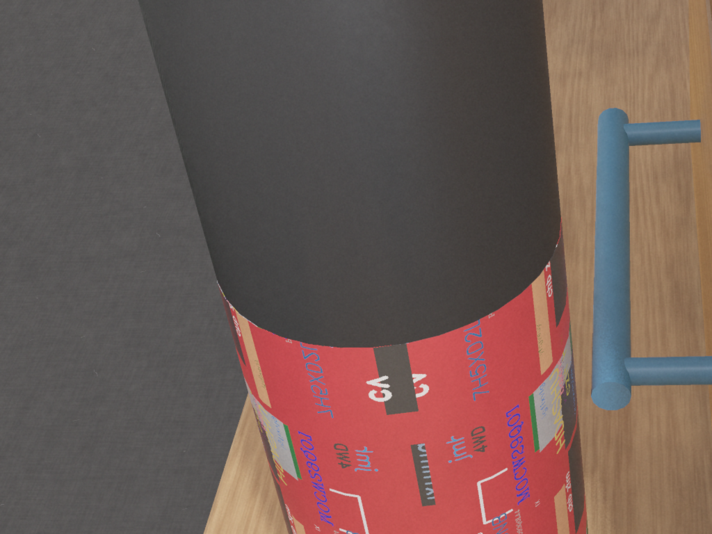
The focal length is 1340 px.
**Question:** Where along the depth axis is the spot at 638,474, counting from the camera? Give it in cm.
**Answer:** 46.9

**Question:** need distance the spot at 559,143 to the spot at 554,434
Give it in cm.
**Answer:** 31.8

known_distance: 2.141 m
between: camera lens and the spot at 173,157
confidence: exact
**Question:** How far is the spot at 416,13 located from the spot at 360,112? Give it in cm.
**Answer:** 2.1

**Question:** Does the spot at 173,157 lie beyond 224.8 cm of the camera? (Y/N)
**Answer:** N.

